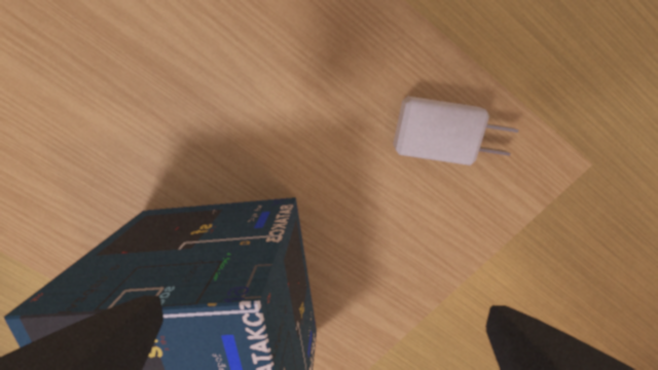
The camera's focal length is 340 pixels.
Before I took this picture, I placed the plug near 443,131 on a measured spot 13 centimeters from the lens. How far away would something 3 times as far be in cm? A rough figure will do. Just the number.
39
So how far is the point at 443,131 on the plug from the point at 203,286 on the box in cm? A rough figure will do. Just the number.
10
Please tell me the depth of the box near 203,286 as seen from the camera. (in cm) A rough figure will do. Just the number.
10
